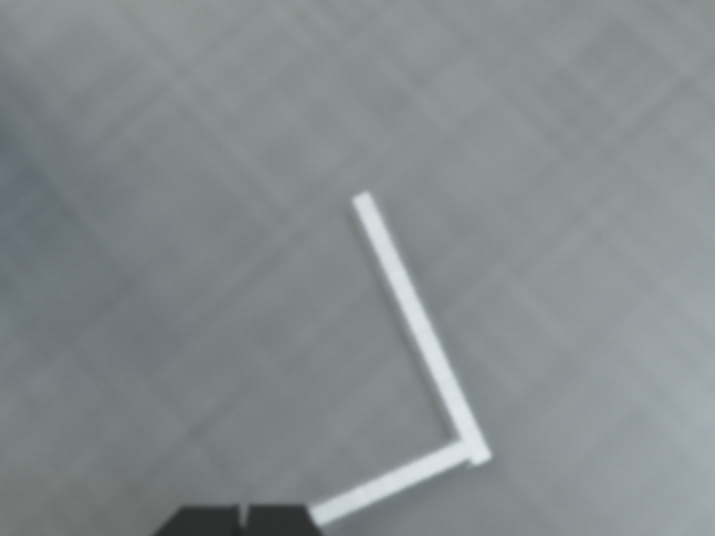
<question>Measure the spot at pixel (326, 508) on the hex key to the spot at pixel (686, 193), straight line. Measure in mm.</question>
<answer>44mm.</answer>
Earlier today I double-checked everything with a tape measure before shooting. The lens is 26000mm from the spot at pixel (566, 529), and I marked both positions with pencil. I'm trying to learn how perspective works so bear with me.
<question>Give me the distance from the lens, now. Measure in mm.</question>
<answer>It looks closer to 88mm, so I'd double-check that 26000mm.</answer>
